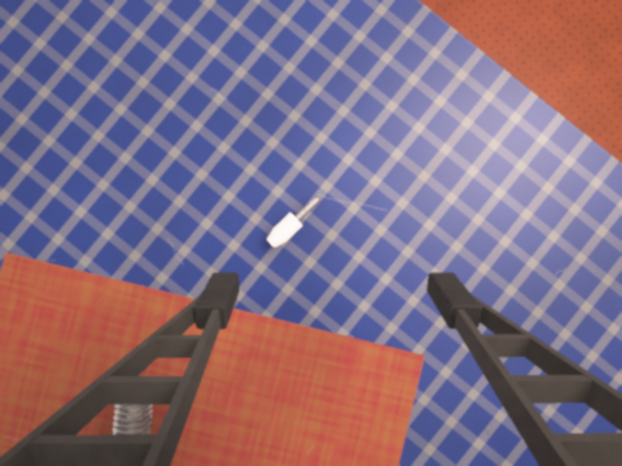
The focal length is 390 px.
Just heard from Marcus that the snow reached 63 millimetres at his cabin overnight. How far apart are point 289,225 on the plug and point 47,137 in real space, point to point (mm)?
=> 154
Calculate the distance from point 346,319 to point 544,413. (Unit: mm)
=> 130
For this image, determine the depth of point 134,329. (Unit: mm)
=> 232
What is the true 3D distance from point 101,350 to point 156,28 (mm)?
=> 194
